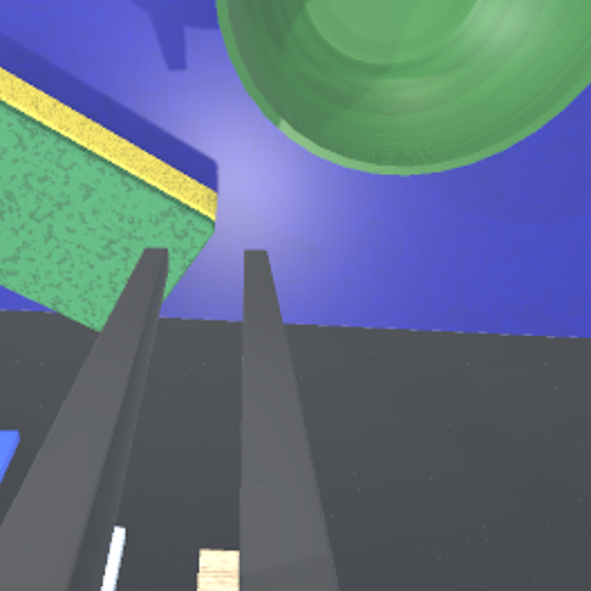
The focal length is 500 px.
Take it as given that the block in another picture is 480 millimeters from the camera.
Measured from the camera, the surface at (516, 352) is 1549 millimeters away.
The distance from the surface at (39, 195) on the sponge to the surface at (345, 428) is 1607 millimeters.
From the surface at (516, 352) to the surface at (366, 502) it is 764 millimeters.
